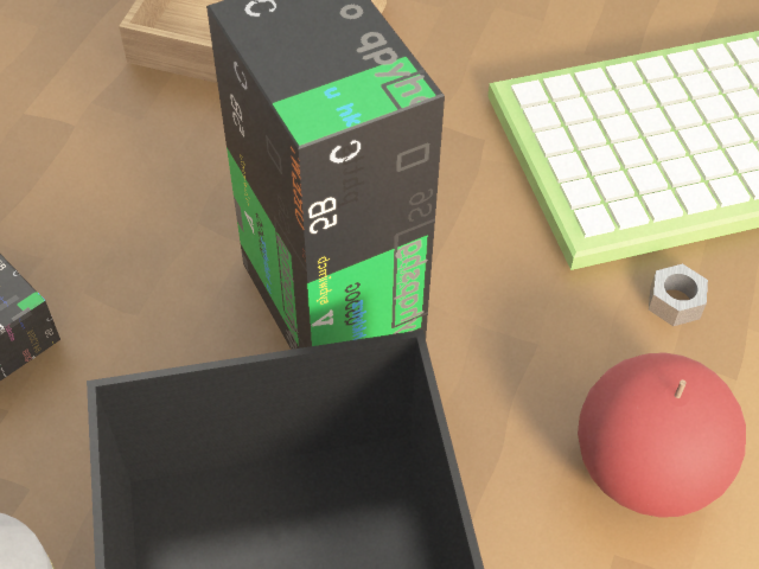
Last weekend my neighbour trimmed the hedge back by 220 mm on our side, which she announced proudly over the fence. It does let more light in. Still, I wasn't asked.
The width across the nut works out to 27 mm.
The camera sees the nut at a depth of 574 mm.
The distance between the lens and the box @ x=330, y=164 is 420 mm.
